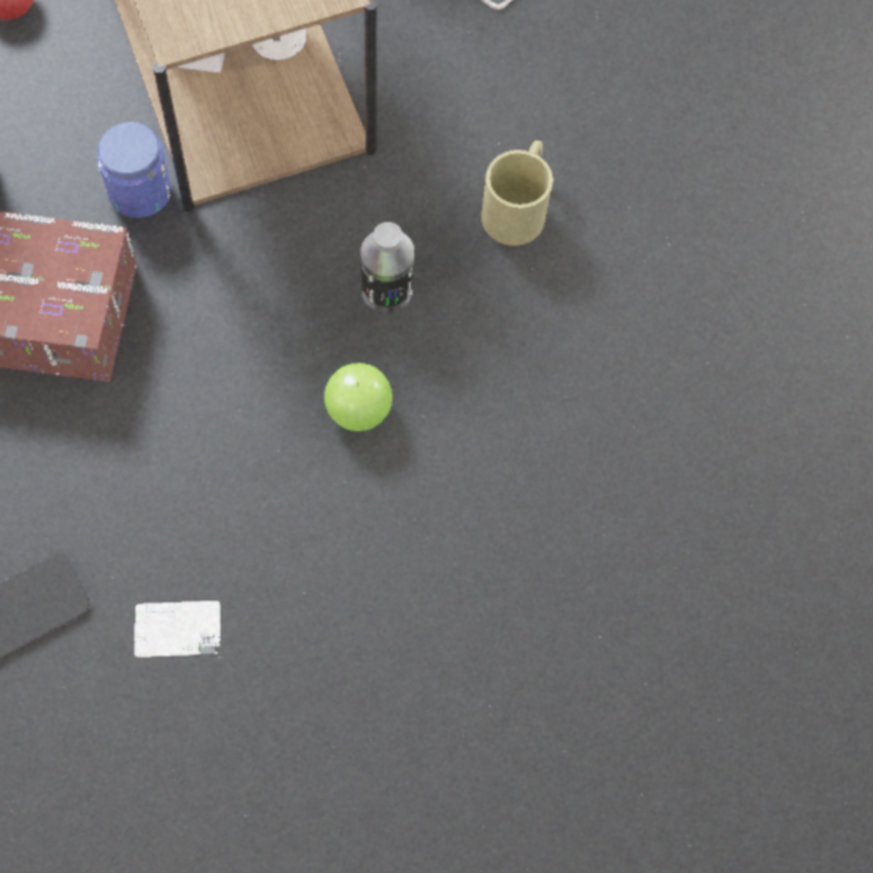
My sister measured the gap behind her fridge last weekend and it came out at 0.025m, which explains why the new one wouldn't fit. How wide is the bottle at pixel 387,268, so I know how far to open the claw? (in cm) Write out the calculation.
Depth ≈ 172.5 cm
Opposite edges: (361, 267), (412, 267)
Size in pixels = 412 - 361 = 51 px
Focal length ≈ 1600 px
Physical size = depth * size in pixels / focal length = 172.5 * 51 / 1600 = 5.5 cm
